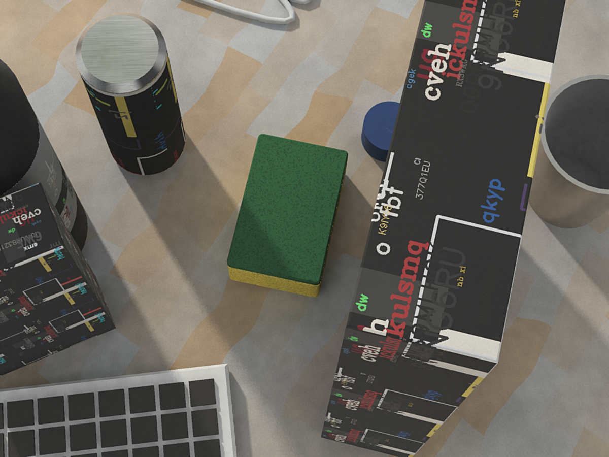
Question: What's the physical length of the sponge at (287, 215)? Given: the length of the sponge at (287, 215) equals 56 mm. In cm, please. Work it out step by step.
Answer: Actual span ≈ 5.6 cm (given)
No estimate is needed, so the answer is 5.6 cm.
